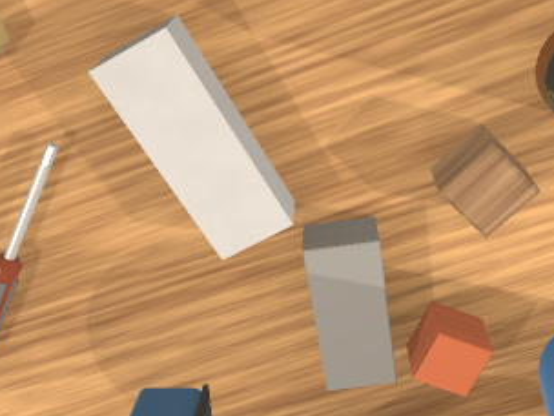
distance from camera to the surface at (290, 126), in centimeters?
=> 31.5 centimetres
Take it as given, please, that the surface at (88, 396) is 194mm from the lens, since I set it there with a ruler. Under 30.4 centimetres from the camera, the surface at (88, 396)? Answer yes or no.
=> yes
